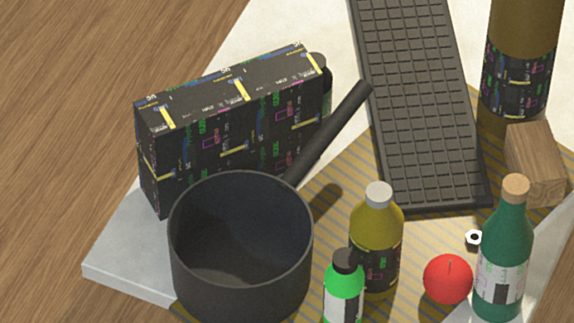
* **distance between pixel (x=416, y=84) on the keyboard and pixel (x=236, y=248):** 0.3 metres.
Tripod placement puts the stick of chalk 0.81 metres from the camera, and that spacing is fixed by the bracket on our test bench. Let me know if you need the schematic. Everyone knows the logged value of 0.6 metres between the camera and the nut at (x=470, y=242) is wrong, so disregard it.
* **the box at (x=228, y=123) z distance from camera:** 2.2 metres.
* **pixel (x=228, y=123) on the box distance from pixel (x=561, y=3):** 0.4 metres.
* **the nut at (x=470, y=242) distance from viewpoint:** 2.3 metres.
